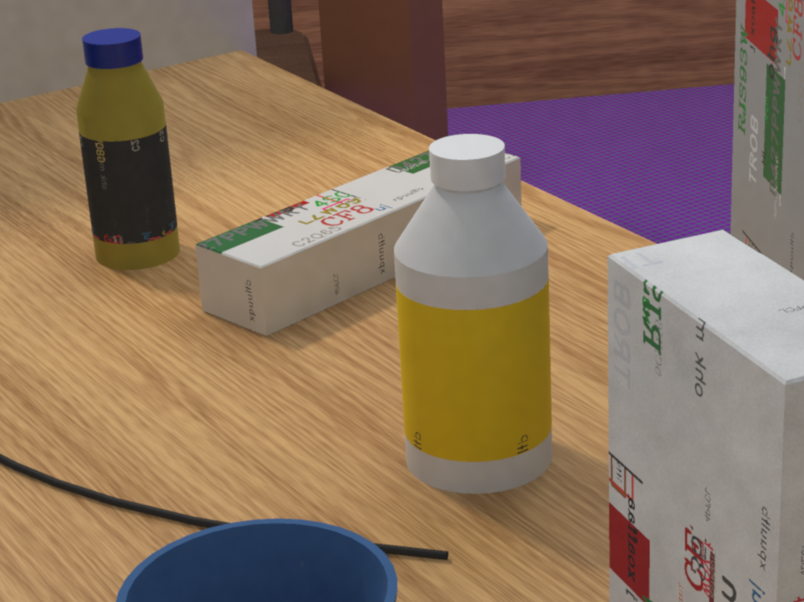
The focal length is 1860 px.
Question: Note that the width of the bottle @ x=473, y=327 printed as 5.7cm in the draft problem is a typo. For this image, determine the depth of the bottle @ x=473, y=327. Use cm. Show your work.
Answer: Actual size: about 6.1 cm
Opposite edges: (397, 315), (549, 311)
Size in pixels = sqrt((549 - 397)^2 + (315 - 311)^2) = 152 px
Depth = focal length * actual size / size in pixels = 1860 * 6.1 / 152 = 74.6 cm
